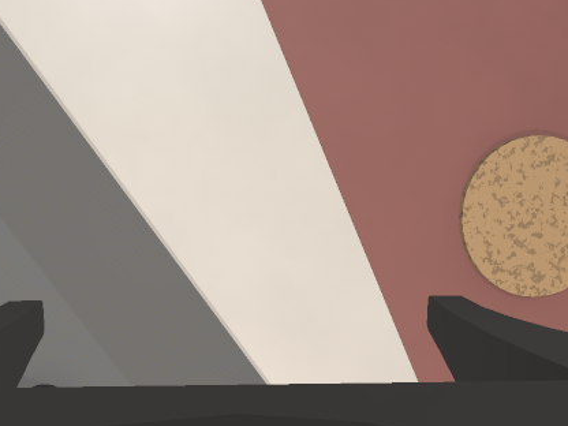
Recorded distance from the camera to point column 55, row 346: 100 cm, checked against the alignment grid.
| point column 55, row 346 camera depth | 100 cm |
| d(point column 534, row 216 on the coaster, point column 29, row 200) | 80.7 cm |
